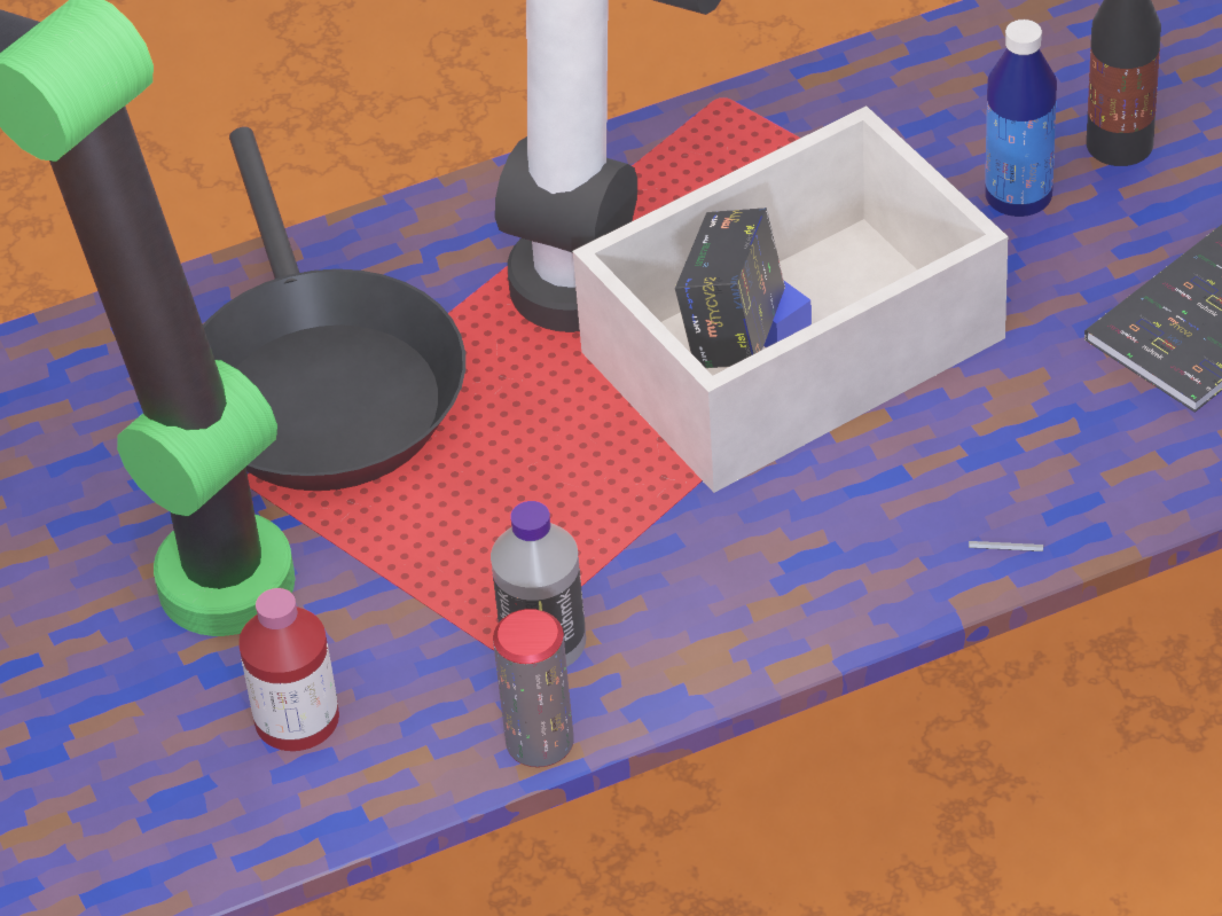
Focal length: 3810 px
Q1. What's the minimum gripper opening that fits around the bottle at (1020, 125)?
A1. About 0.06 m.

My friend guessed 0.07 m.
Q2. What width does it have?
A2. About 0.06 m.

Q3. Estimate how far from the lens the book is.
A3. About 3.23 m.

